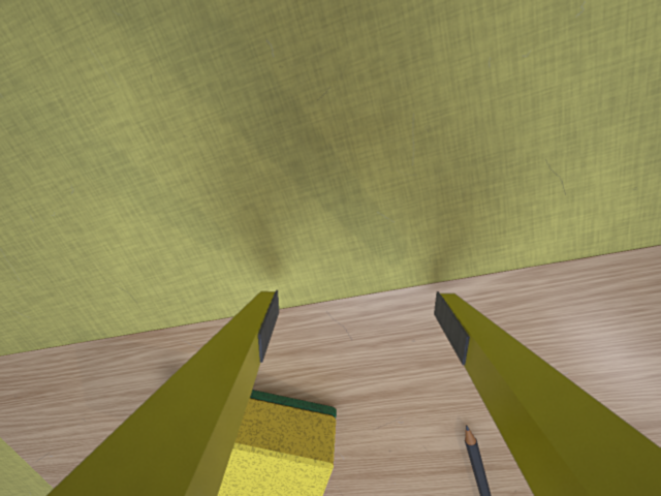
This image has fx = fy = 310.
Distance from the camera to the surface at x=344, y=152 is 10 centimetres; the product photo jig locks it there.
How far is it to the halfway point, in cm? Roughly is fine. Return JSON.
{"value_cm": 5}

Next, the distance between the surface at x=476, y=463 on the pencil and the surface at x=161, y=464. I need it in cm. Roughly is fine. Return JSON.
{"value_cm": 16}

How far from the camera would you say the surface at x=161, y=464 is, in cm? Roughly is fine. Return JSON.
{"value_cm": 5}

